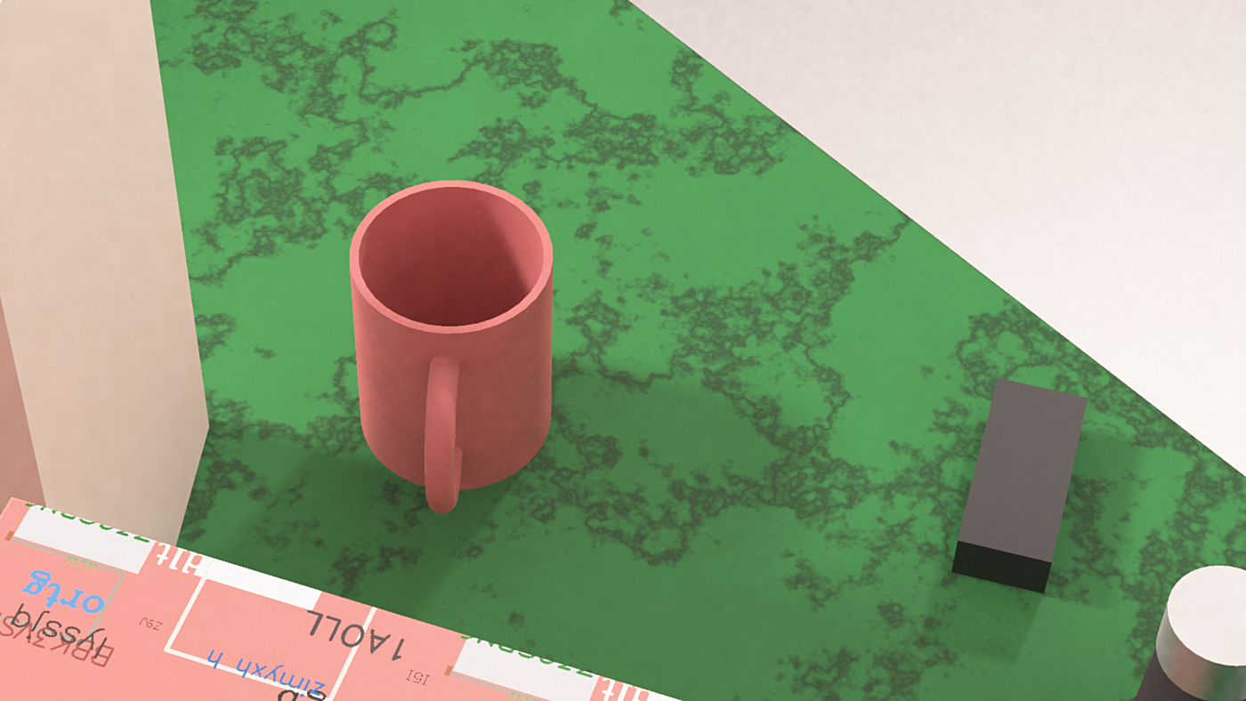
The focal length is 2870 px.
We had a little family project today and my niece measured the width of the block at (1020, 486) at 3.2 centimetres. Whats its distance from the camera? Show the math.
Physical size = 3.2 cm (given)
Endpoints: (974, 475), (1065, 495)
Apparent size = √((1065 - 974)² + (495 - 475)²) = 93 px
Depth = focal length × physical size / apparent size = 2870 × 3.2 / 93 = 98.8 cm
